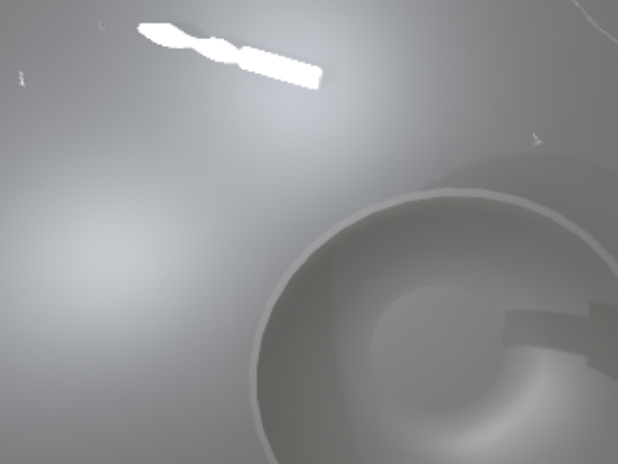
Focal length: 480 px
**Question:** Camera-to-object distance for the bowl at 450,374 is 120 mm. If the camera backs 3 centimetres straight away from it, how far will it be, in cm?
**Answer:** 15 centimetres

